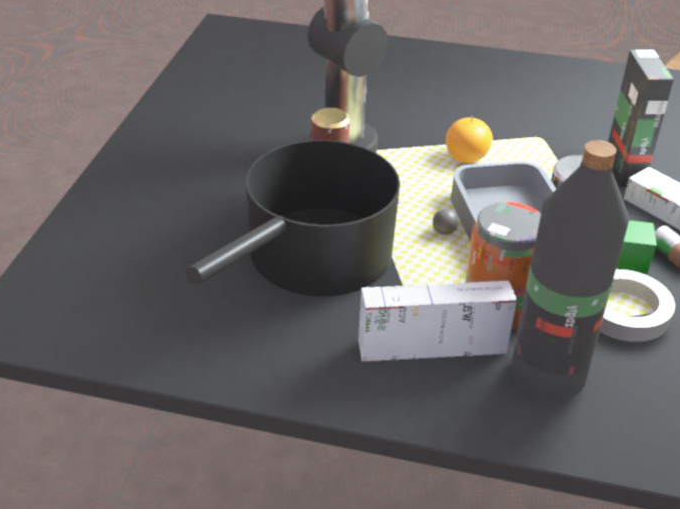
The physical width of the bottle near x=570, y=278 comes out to 8.5 cm.
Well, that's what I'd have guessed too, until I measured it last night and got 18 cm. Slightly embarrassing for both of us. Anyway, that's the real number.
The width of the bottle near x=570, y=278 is 18 cm.
